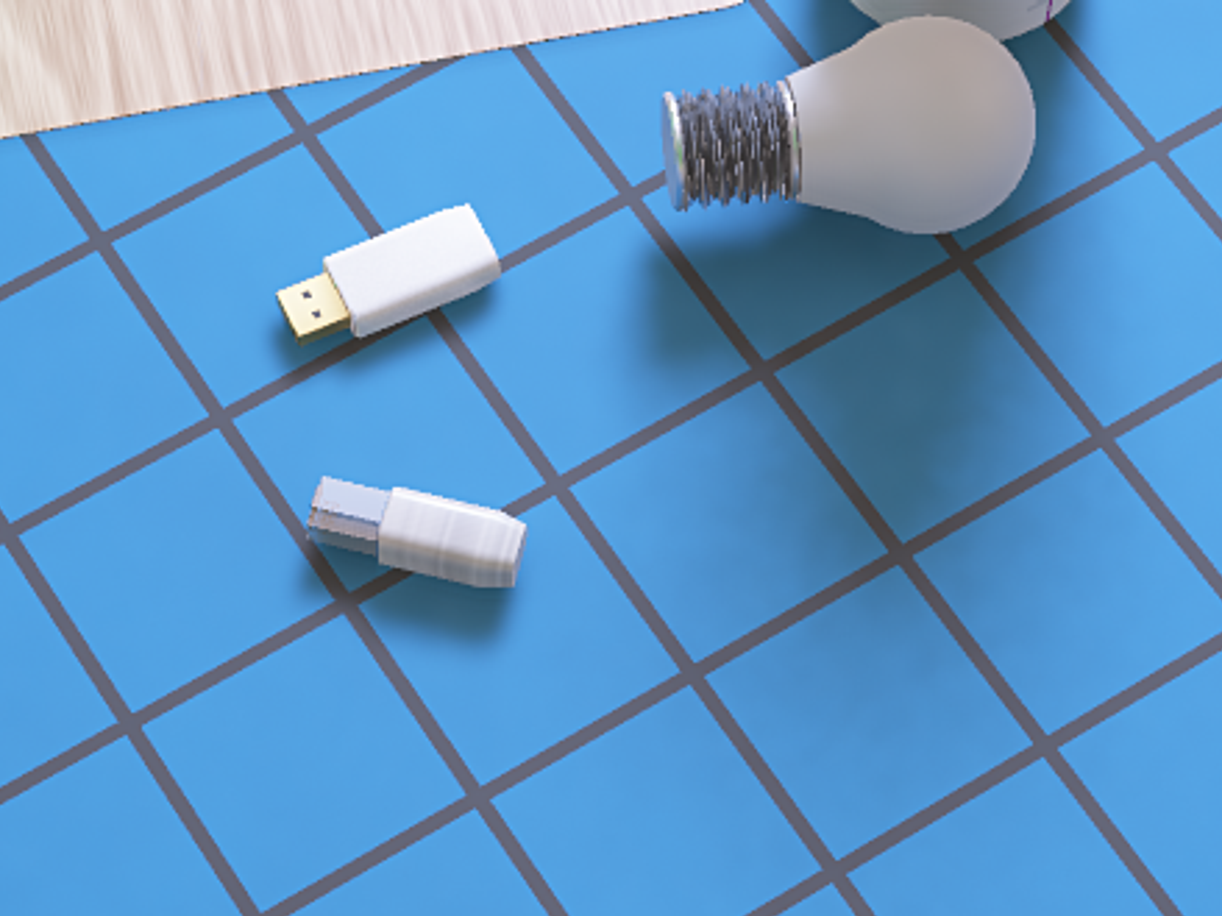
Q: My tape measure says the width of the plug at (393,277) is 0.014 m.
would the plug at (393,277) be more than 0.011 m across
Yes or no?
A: Yes
